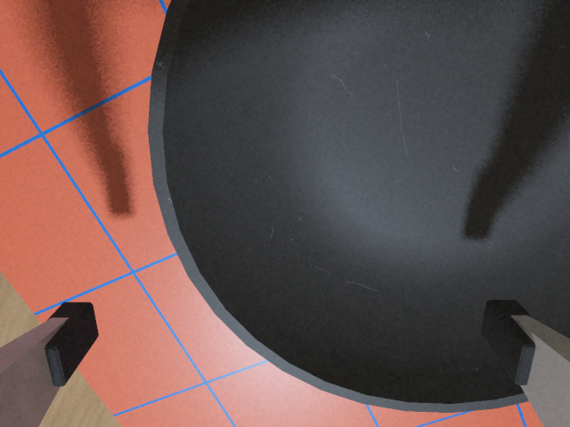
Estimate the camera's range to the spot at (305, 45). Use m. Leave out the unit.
0.098
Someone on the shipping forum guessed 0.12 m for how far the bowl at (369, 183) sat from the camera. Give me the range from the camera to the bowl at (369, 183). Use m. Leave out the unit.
0.112
